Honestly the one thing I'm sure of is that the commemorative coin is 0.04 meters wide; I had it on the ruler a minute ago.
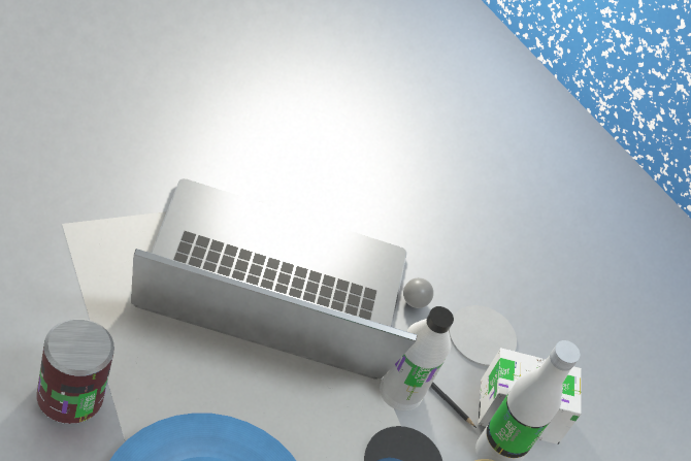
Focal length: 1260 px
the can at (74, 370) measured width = 0.07 meters.
